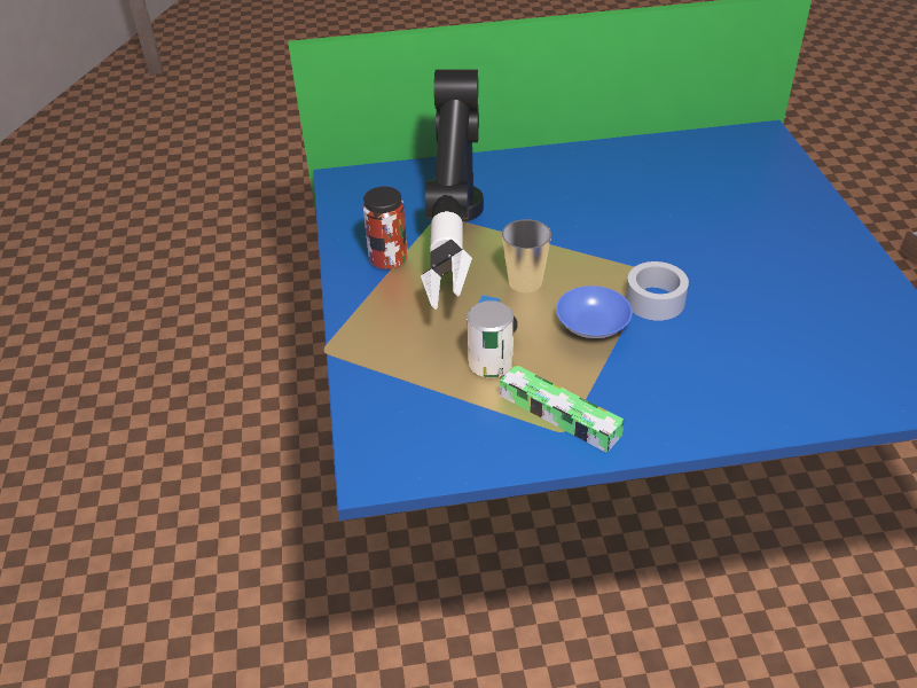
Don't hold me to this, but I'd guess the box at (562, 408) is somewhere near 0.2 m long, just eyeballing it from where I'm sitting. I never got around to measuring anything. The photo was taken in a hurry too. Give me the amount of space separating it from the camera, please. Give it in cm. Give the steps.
True size: about 20.7 cm
Opposite edges: (503, 376), (618, 438)
Apparent size = sqrt((618 - 503)^2 + (438 - 376)^2) = 131 px
Focal length: about 940 px
Distance = focal length * true size / apparent size = 940 * 20.7 / 131 = 148.5 cm
